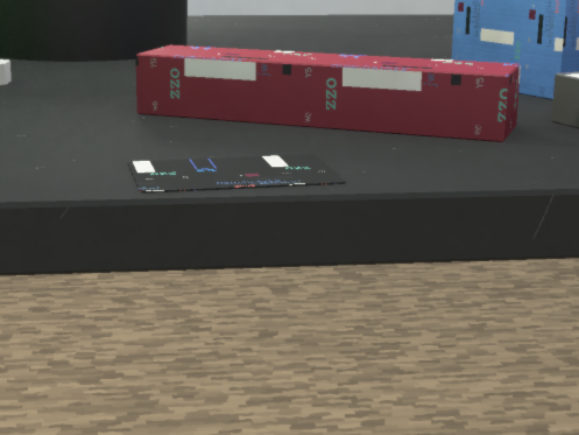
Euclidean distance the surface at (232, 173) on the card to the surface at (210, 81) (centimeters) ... 13
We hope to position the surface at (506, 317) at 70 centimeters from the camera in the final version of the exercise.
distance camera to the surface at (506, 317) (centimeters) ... 286
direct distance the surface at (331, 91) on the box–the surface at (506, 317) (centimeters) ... 238
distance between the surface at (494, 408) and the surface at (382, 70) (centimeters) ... 189
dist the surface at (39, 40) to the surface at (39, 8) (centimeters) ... 2
